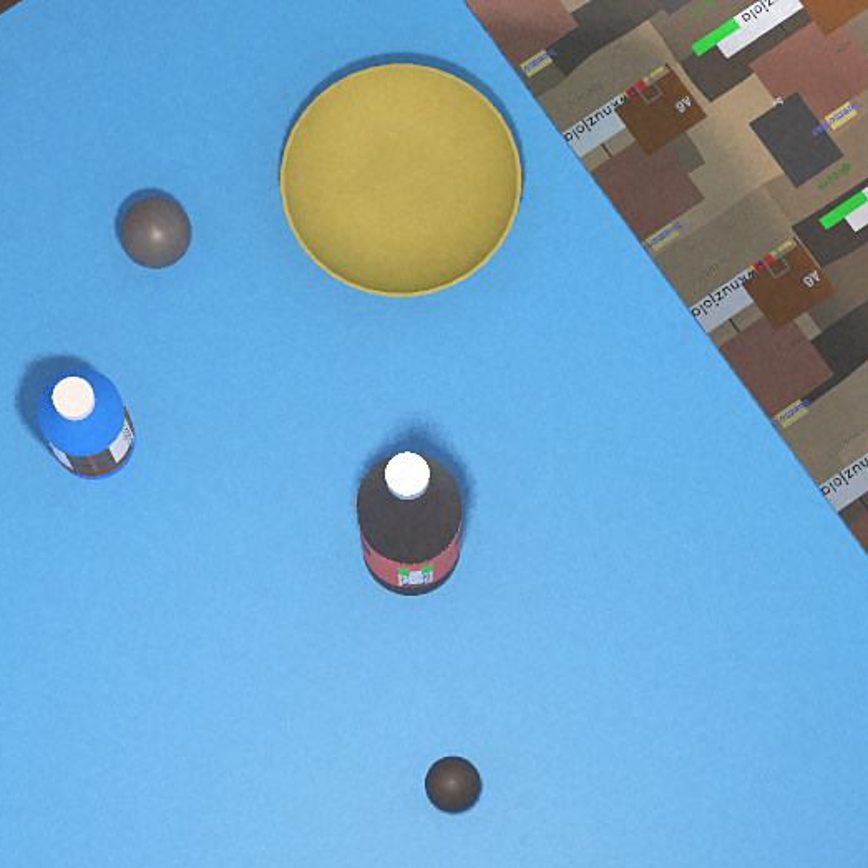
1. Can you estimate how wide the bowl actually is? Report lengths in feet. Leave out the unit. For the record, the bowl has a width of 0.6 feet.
0.6
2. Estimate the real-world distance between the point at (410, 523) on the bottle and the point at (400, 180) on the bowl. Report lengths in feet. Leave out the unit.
1.2
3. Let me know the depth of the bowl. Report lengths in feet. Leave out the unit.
8.6
